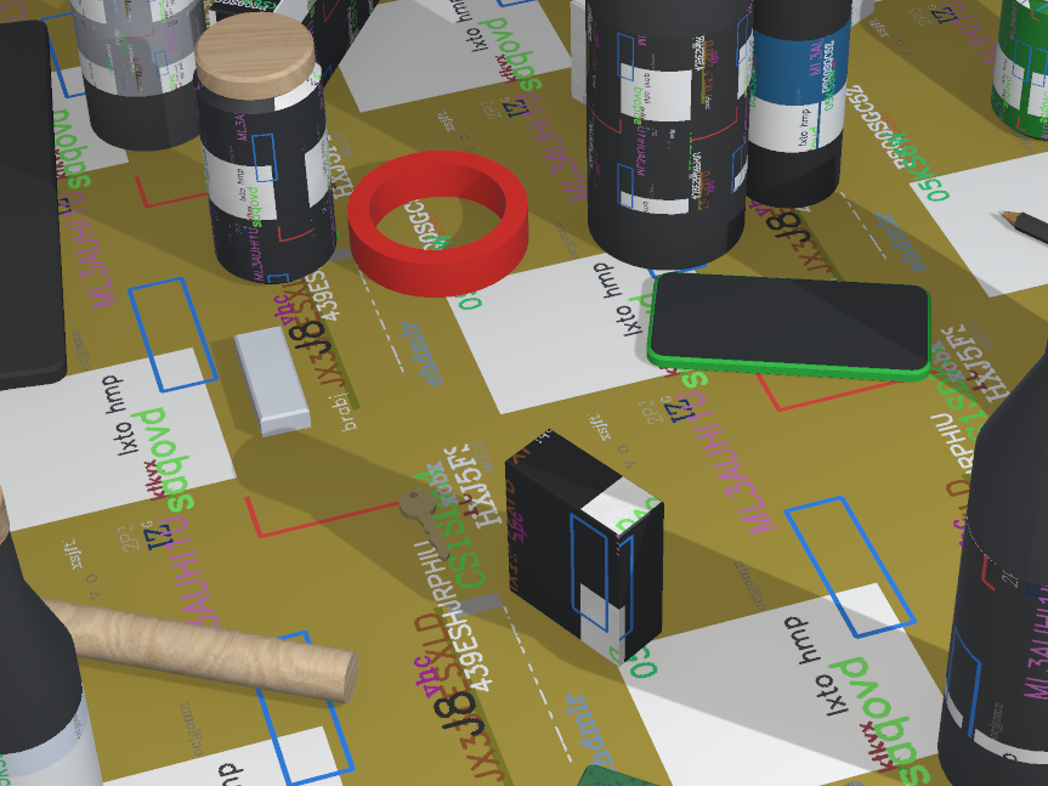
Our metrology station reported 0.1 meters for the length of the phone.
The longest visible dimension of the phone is 0.1 meters.
